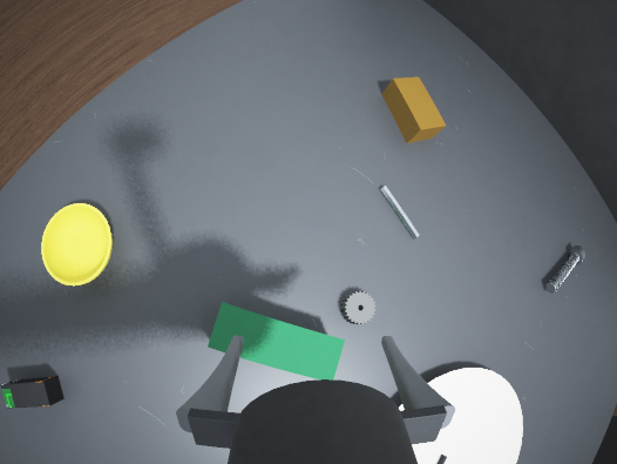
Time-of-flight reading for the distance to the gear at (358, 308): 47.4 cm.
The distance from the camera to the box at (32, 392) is 28.8 cm.
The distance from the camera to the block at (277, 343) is 36.7 cm.
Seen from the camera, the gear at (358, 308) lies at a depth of 47.4 cm.
